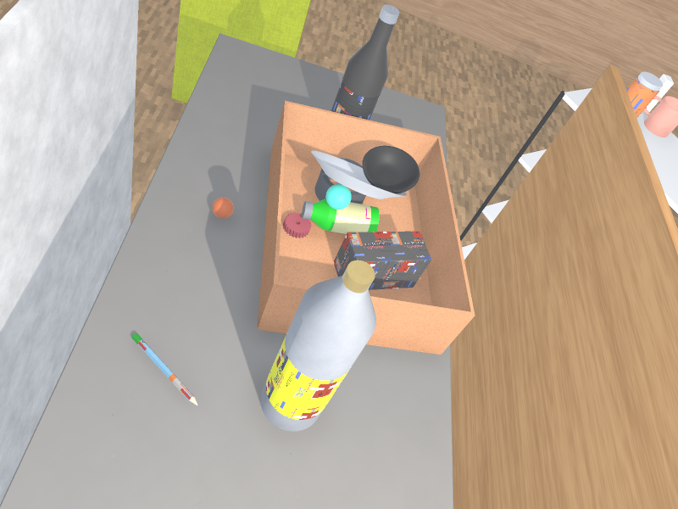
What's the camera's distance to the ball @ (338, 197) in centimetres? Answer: 97.1 cm.
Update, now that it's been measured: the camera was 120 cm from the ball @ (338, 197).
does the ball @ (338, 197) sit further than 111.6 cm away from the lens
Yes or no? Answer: Yes.
